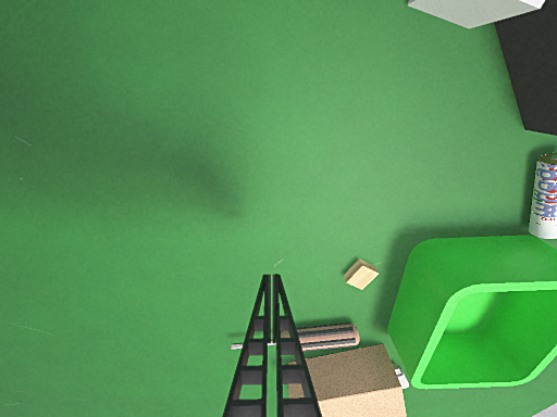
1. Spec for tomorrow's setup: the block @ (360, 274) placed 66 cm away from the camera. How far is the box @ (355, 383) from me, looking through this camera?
24 cm
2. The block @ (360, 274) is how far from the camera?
20 cm
